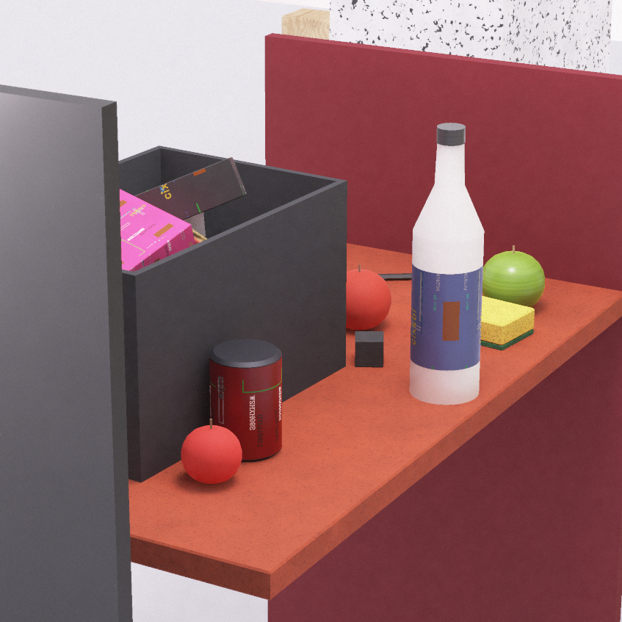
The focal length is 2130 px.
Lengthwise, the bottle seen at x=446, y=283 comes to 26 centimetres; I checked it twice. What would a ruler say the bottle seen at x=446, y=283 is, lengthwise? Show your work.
Actual size = 26.0 cm, as given
Answer: 26.0 cm
